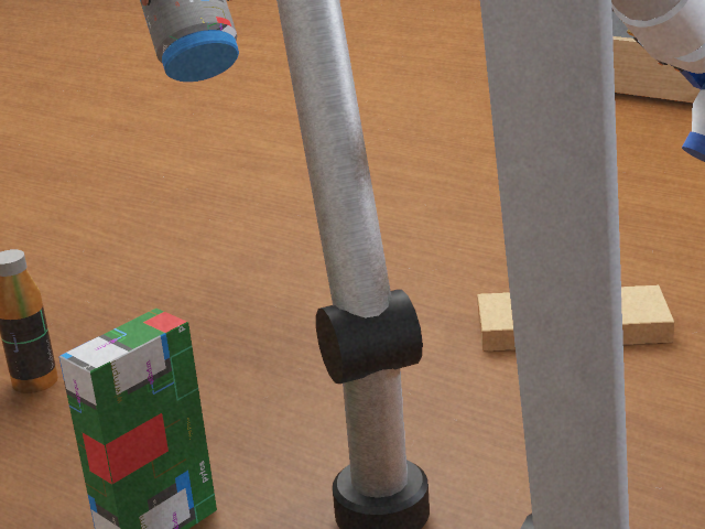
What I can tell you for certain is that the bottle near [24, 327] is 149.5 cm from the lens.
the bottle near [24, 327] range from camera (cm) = 149.5
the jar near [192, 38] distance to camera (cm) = 155.2
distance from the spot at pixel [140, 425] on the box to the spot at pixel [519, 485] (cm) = 40.6
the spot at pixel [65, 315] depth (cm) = 171.8
